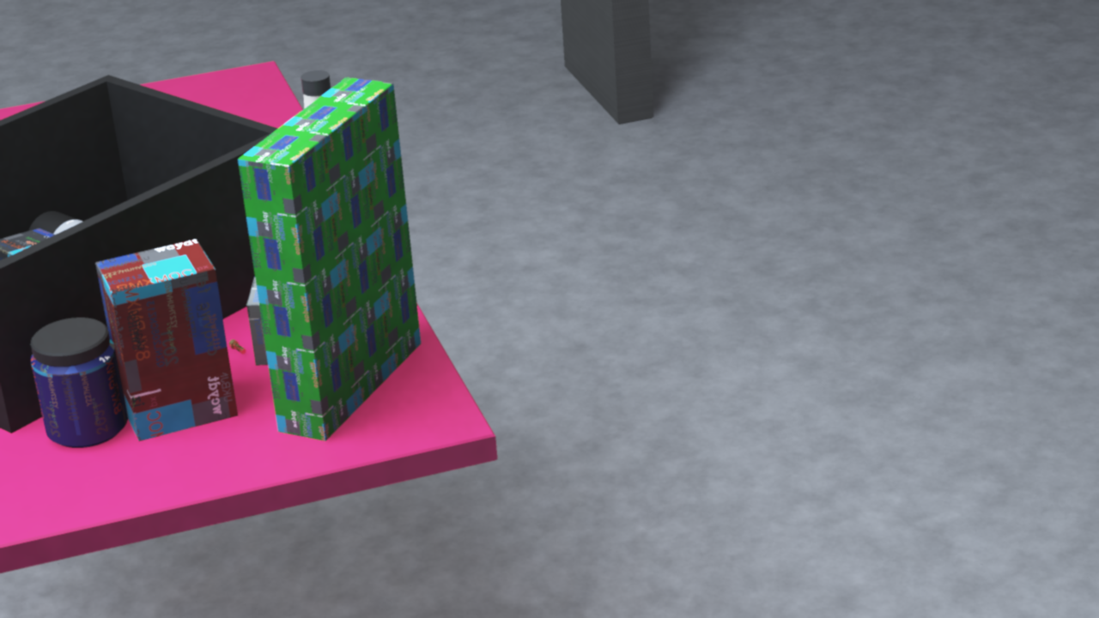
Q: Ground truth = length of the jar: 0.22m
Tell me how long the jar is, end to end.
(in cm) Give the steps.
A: Actual size = 22.0 cm (as stated)
No estimate is needed, so the answer is 22.0 cm.
